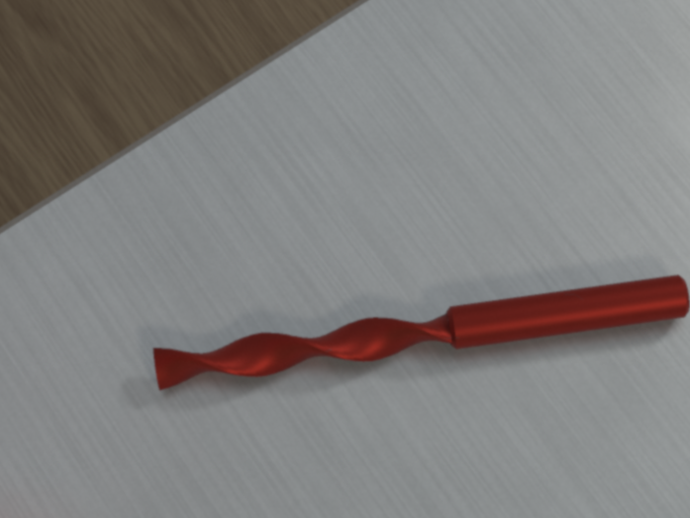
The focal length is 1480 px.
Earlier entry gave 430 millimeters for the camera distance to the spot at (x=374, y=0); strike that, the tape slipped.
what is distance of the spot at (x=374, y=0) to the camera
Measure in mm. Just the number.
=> 266
